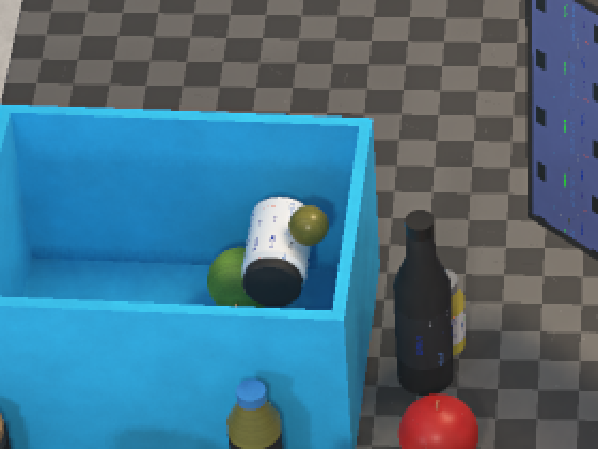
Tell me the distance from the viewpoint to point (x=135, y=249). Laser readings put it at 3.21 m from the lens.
3.21 m
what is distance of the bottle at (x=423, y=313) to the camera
3.01 m
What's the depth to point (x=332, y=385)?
2.96 m
